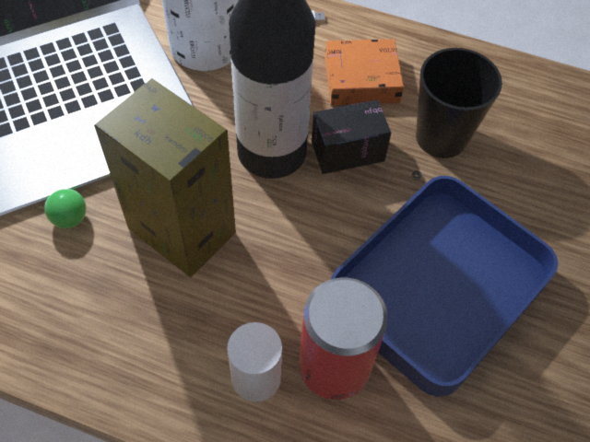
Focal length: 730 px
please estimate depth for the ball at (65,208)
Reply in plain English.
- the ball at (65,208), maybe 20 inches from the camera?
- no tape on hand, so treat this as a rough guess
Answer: The ball at (65,208) has a depth from the camera of 27.9 inches.
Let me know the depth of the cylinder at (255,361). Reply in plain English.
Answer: The depth at the cylinder at (255,361) is 23.4 inches.
